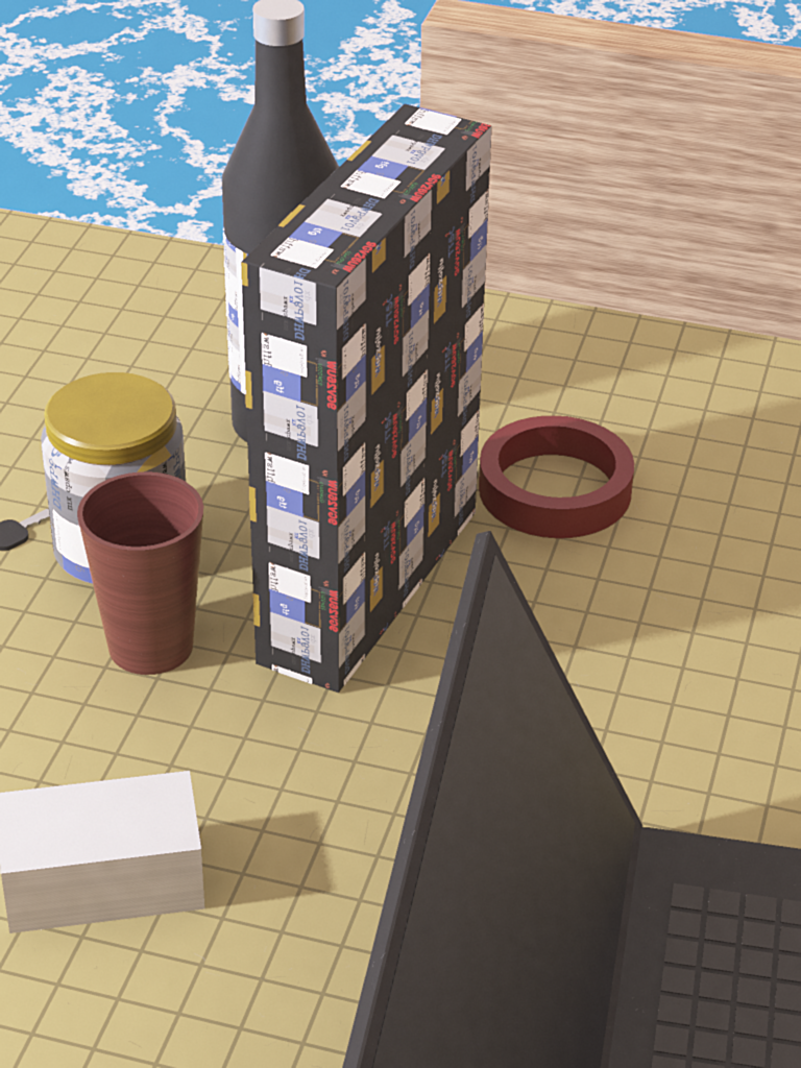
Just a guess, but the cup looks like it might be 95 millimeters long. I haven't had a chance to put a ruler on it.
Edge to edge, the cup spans 61 millimeters.
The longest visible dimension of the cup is 119 millimeters.
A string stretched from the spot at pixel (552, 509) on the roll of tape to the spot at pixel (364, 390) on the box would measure 240 millimeters.
